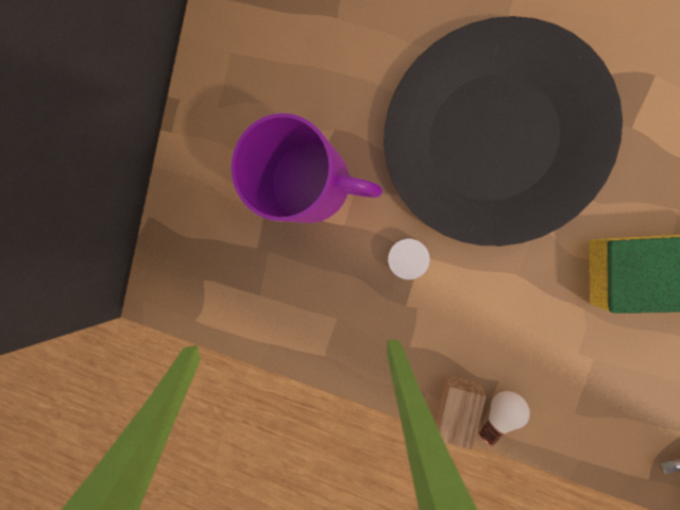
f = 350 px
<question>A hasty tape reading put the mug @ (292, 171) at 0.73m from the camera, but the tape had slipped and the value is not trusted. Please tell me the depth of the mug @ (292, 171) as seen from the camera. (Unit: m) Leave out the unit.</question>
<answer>0.354</answer>
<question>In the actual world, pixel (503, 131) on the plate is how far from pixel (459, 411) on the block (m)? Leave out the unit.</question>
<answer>0.258</answer>
